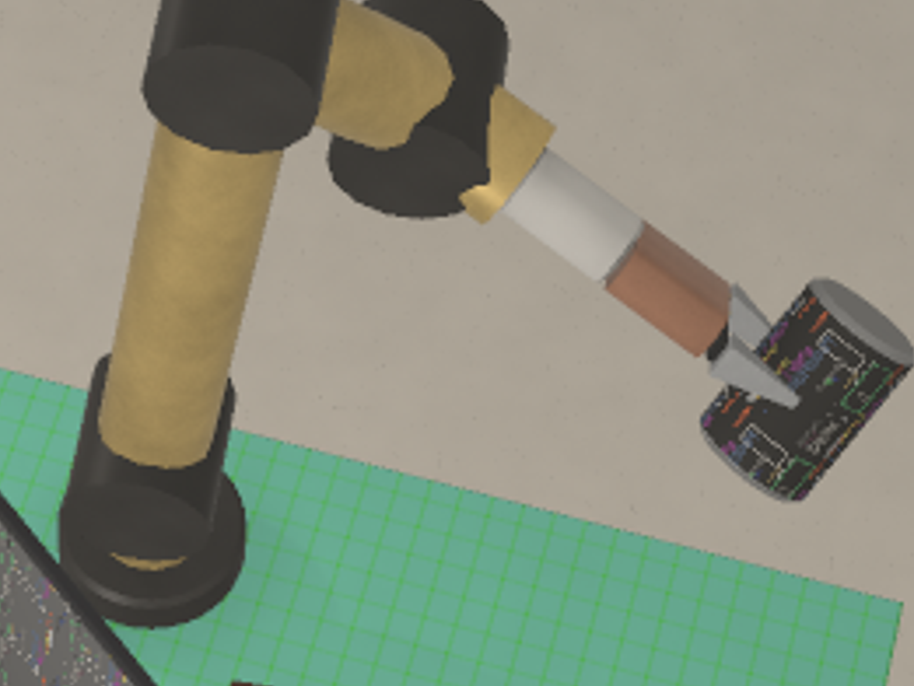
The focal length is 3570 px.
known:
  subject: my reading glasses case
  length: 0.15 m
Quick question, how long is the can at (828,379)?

about 0.12 m

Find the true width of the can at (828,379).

about 0.07 m

